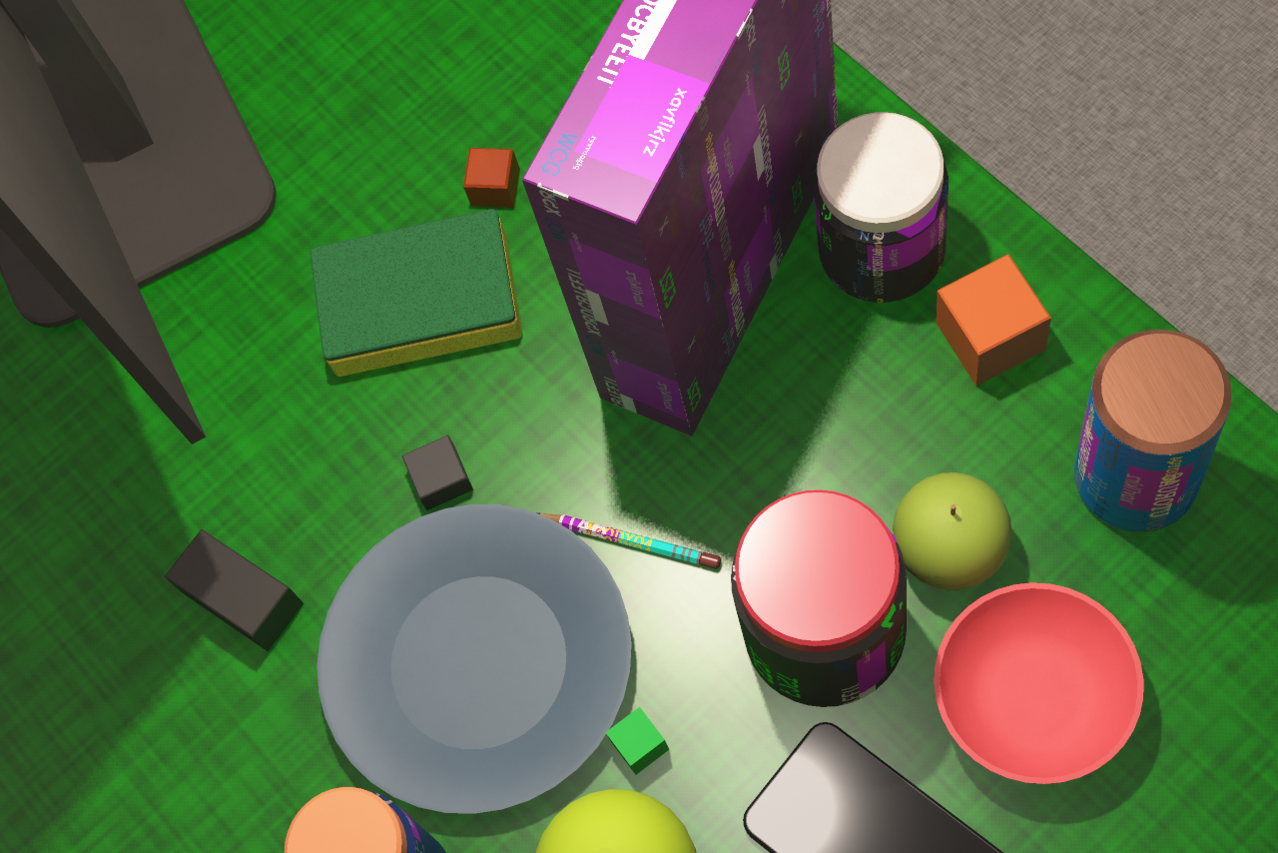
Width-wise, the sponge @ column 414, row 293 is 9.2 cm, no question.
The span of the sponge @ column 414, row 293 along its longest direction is 13.5 cm.
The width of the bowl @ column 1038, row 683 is 12.4 cm.
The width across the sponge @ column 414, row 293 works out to 9.2 cm.
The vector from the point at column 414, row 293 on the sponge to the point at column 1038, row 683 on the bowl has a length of 48.8 cm.
